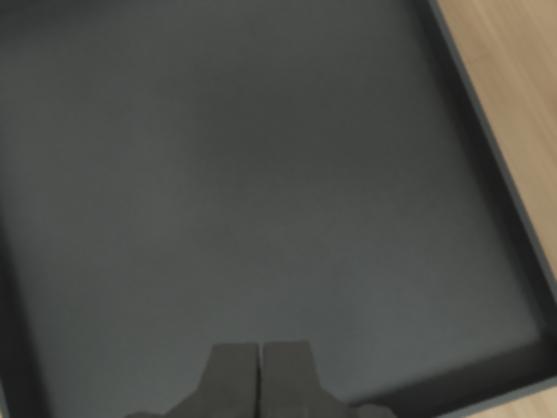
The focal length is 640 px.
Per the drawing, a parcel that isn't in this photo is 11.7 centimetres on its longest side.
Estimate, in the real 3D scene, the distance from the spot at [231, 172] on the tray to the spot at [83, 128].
Around 6.5 centimetres
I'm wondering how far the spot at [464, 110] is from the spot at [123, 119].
Around 13.5 centimetres
